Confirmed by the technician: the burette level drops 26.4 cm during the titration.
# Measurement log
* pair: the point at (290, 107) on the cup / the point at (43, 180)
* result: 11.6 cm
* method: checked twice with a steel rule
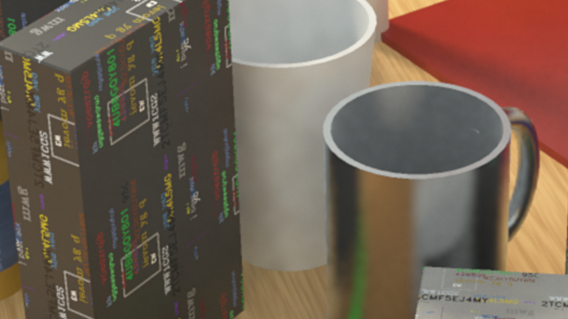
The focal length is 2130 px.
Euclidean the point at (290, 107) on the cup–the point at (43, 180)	11.6 cm
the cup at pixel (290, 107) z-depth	82.3 cm
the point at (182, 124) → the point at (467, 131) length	11.4 cm
